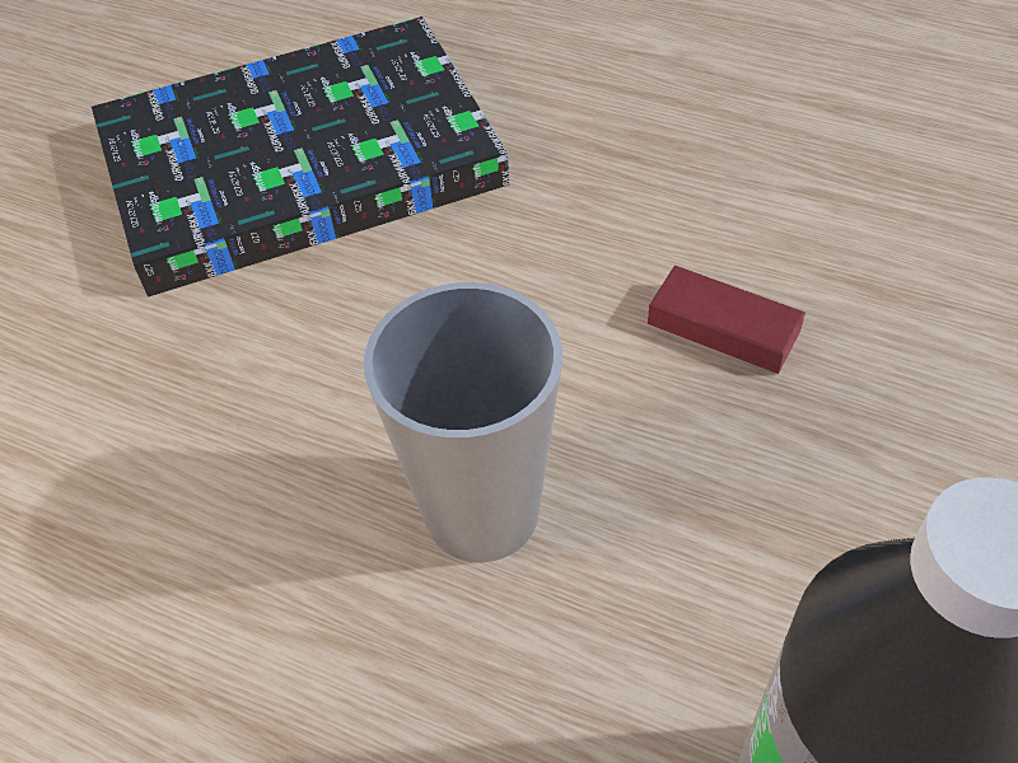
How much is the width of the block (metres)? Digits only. 0.03
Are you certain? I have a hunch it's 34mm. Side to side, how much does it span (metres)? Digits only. 0.03
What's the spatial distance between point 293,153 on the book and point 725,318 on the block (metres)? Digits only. 0.236
